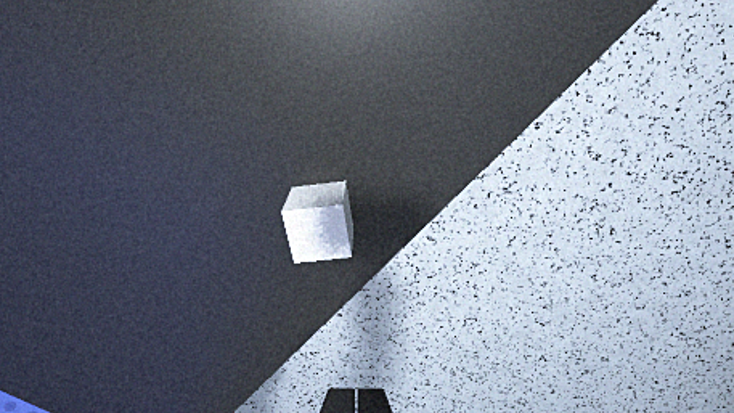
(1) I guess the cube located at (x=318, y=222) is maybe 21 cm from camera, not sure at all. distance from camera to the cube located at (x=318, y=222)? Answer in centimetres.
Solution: about 24 cm
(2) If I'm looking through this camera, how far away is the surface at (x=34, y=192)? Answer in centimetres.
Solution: about 27 cm
